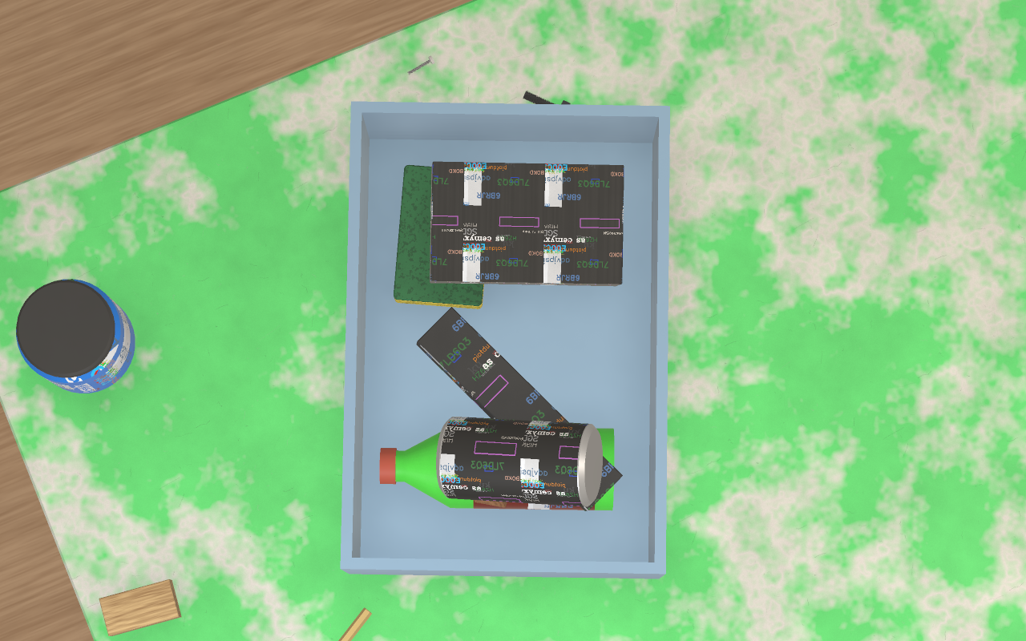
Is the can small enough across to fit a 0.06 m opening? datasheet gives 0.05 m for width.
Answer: yep
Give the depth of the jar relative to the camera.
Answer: It's 1.8 m away.
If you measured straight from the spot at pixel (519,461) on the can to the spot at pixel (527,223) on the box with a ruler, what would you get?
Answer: It comes to 0.16 m.
